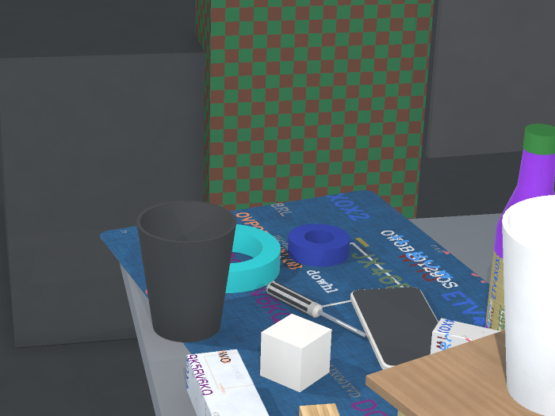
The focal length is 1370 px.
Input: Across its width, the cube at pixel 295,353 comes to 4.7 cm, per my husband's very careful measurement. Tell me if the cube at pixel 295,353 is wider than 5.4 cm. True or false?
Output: False.
